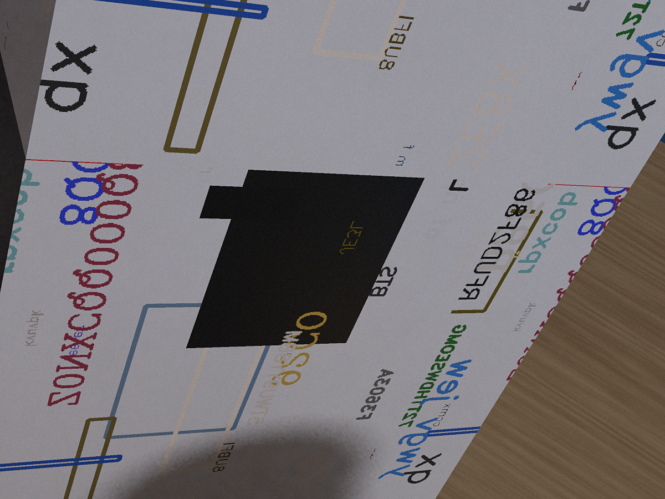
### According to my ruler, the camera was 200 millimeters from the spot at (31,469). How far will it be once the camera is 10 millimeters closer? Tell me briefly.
Going by the figure you gave, it's 190 millimeters.

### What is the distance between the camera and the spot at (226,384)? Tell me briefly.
The depth is 202 millimeters.

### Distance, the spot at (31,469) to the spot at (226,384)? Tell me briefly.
Straight line: 39 millimeters.

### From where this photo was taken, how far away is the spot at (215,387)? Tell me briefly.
Depth: 202 millimeters.

